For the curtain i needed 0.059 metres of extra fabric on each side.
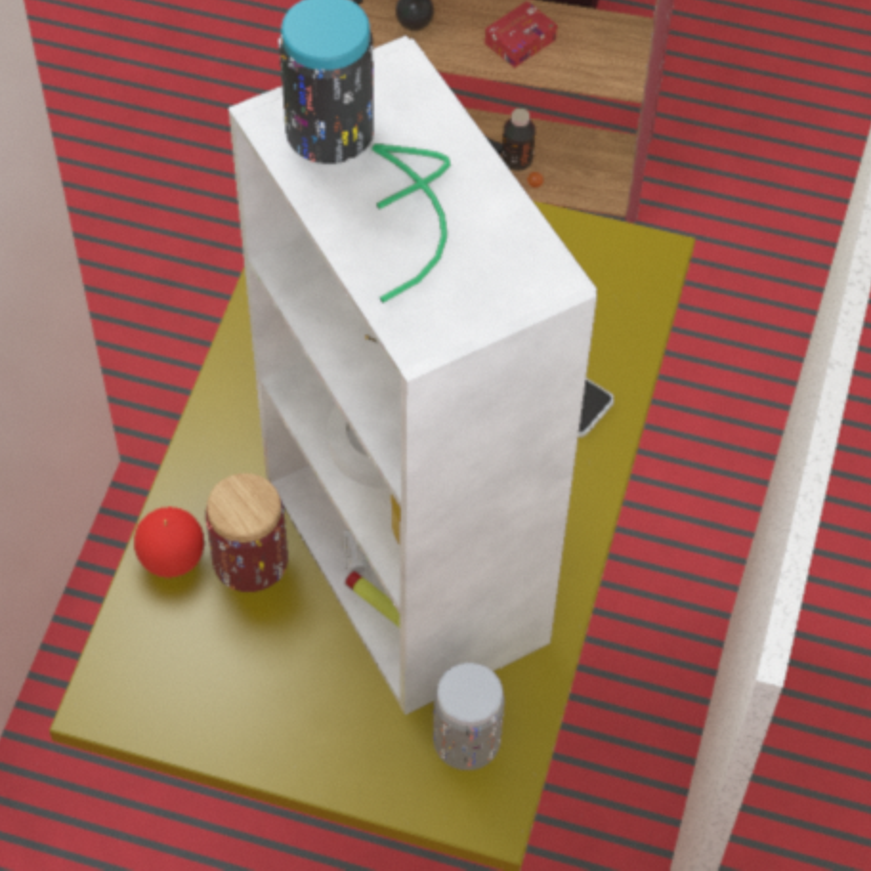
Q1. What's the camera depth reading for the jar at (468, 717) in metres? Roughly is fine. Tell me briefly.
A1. The camera is 2.1 metres from the jar at (468, 717).

